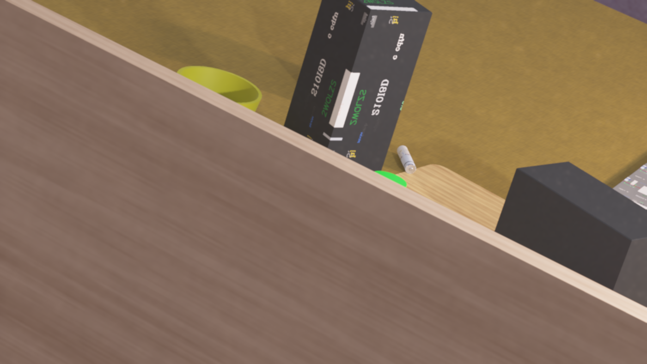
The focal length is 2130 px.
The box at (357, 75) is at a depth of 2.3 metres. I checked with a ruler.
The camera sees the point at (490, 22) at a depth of 3.3 metres.
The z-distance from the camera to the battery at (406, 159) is 2.6 metres.
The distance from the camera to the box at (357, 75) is 2.3 metres.
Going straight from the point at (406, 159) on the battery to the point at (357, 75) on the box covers 0.3 metres.
